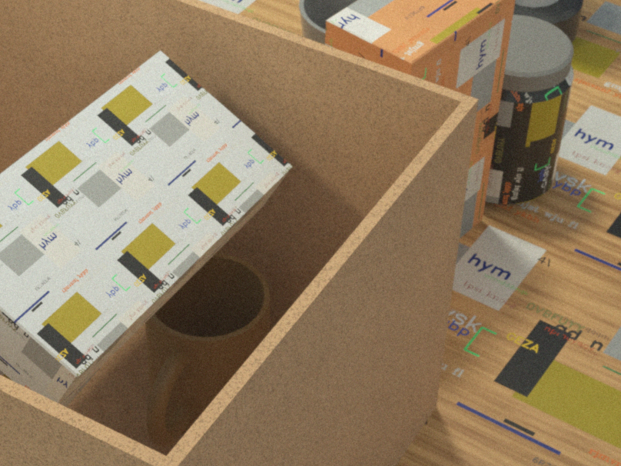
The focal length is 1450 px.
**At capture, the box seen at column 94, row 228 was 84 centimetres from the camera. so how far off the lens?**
84 centimetres

